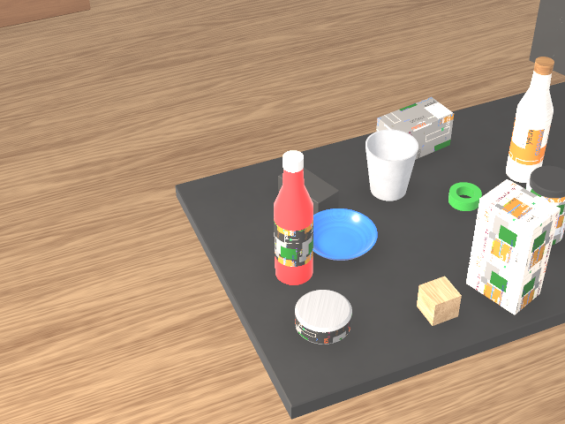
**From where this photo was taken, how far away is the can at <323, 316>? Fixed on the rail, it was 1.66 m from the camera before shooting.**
1.66 m

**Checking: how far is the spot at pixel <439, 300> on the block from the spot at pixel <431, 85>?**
2.14 m

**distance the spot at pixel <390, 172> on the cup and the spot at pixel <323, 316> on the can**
0.39 m

